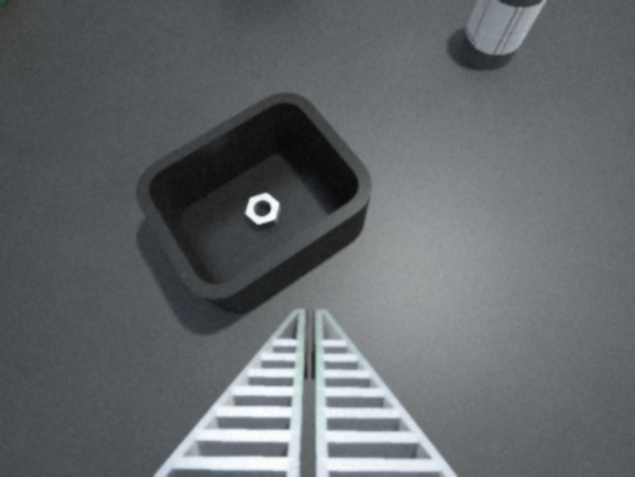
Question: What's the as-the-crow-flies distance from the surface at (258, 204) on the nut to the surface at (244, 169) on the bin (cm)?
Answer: 3 centimetres

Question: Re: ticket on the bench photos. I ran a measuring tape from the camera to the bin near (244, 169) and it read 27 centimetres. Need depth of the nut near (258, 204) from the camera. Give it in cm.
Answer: 26 centimetres

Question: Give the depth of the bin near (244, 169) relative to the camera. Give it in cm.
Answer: 27 centimetres

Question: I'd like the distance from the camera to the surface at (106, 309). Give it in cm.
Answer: 25 centimetres

